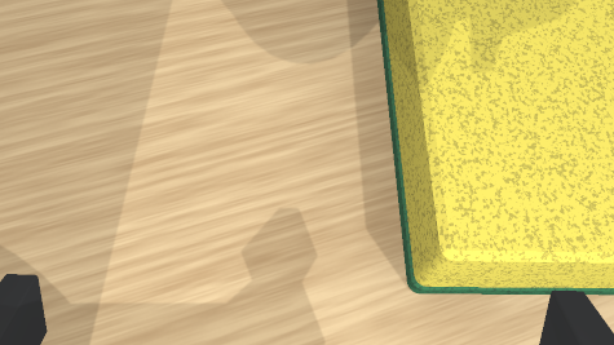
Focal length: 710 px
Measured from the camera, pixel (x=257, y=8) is 0.235 m away.
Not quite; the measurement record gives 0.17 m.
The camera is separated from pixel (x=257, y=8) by 0.17 m.
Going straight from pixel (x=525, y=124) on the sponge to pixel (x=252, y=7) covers 0.071 m.
